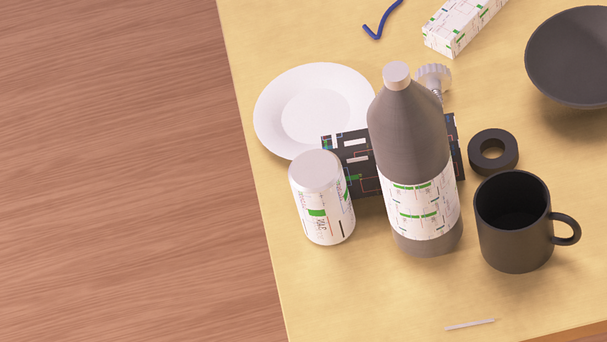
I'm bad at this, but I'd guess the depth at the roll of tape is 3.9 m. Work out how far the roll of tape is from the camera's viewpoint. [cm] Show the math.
Real span ≈ 6.3 cm
Opposite edges: (468, 158), (517, 143)
Span in the image = √((517 - 468)² + (158 - 143)²) = 51 px
Focal length ≈ 1830 px
Distance from the camera = focal length · real span / span in the image = 1830 · 6.3 / 51 = 226.1 cm
